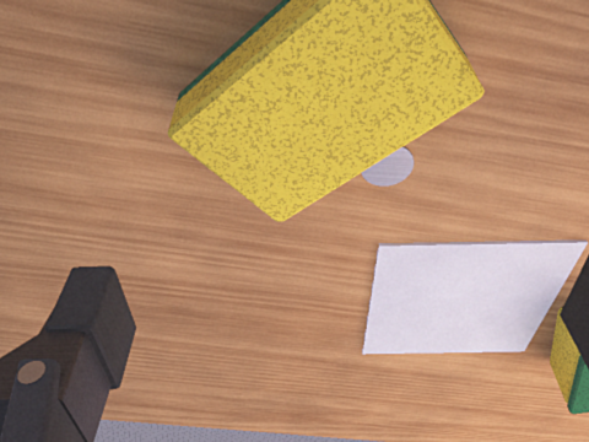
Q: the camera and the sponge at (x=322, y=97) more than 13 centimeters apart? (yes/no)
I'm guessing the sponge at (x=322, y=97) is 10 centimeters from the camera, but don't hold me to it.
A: yes
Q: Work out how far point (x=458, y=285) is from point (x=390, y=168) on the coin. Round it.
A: 10 centimeters
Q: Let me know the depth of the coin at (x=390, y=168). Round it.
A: 23 centimeters
